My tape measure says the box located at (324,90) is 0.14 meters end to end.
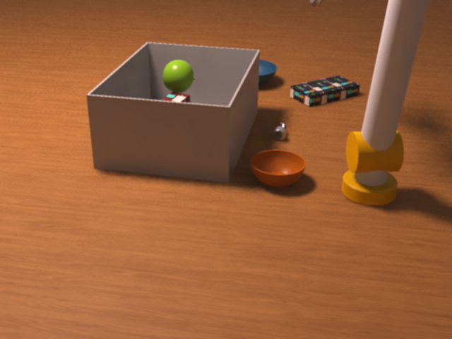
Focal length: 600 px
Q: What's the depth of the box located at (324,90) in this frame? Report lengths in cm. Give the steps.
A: Real size = 14.0 cm, as given
Endpoints: (293, 98), (357, 83)
Size in the image = sqrt((357 - 293)^2 + (98 - 83)^2) = 66 px
Depth = focal length * real size / size in the image = 600 * 14.0 / 66 = 127.3 cm
